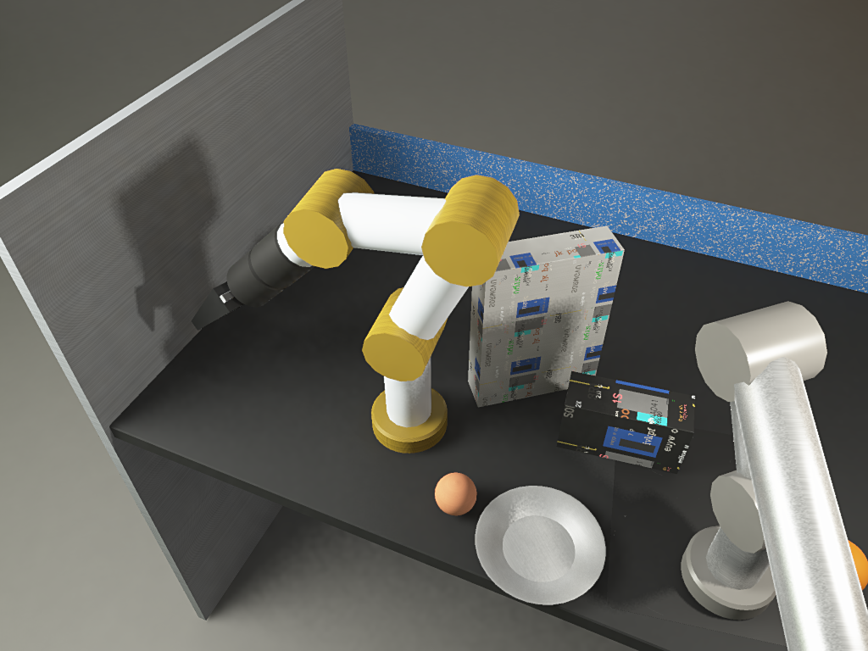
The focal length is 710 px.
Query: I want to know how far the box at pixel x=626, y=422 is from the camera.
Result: 0.972 m
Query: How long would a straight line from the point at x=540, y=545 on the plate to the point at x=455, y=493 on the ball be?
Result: 0.131 m
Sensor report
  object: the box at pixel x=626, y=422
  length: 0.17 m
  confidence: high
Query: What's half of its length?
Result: 0.085 m
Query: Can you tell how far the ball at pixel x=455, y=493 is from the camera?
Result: 0.921 m
